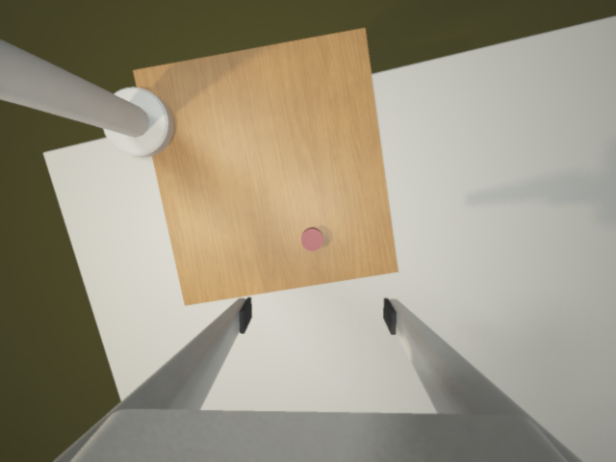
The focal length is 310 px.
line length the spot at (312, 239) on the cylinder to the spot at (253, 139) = 6.4 inches
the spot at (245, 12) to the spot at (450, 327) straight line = 49.4 inches
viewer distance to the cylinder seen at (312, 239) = 17.1 inches
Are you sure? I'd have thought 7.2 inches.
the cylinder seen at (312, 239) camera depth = 17.1 inches
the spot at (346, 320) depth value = 18.6 inches
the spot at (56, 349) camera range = 52.2 inches
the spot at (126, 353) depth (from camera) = 19.1 inches
